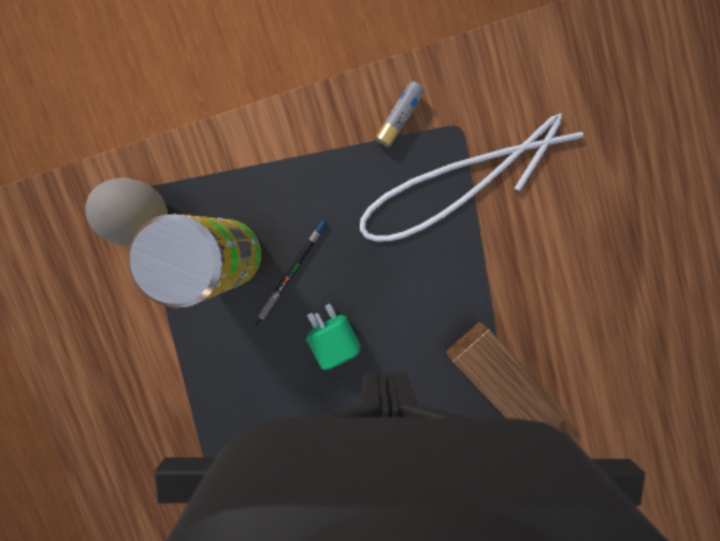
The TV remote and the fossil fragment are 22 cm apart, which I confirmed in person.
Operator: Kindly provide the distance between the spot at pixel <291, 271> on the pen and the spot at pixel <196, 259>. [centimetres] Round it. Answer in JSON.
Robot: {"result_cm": 12}
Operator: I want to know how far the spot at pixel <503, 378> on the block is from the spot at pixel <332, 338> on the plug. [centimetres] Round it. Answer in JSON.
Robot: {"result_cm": 18}
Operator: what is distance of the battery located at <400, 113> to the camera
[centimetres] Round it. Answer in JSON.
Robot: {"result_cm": 33}
